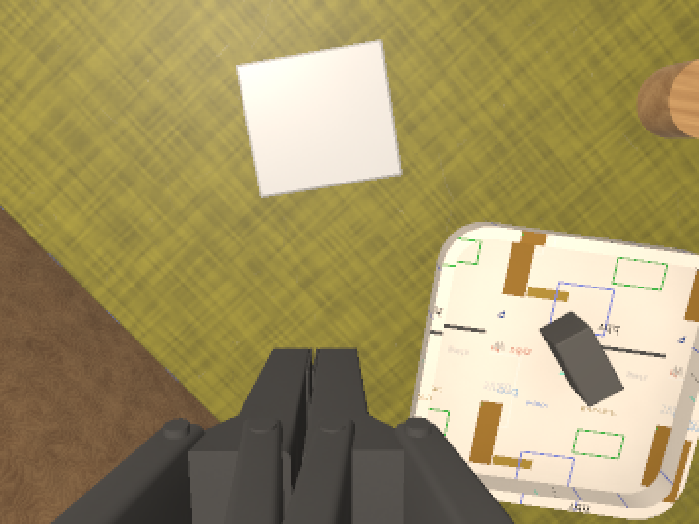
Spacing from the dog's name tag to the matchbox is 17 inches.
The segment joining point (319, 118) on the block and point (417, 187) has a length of 4.5 inches.
